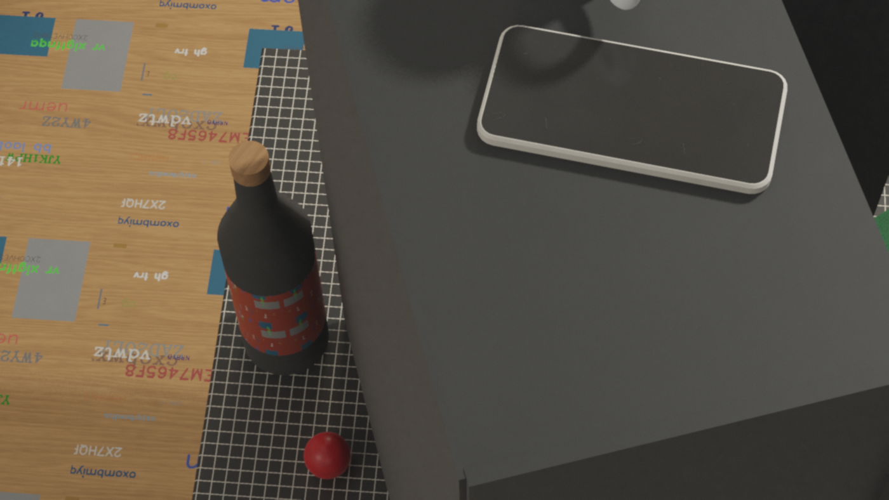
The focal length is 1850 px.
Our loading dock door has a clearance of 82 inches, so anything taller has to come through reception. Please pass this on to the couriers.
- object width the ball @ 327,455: 1.5 inches
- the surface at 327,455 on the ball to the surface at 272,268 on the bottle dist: 7.2 inches
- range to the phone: 36.3 inches
